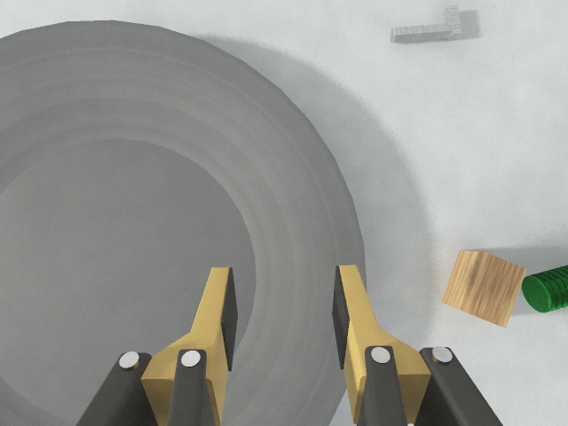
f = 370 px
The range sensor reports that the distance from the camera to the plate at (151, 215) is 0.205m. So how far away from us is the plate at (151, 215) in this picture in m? 0.205m.
